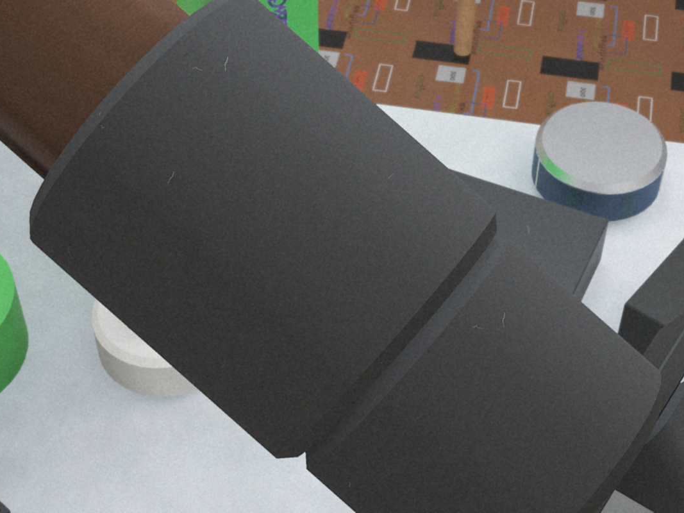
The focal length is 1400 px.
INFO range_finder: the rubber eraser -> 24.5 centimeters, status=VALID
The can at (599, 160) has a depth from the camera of 89 centimeters.
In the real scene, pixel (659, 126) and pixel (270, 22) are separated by 189.5 centimeters, point to point.
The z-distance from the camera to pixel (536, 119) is 212.9 centimeters.
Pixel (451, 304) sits 28 centimeters from the camera.
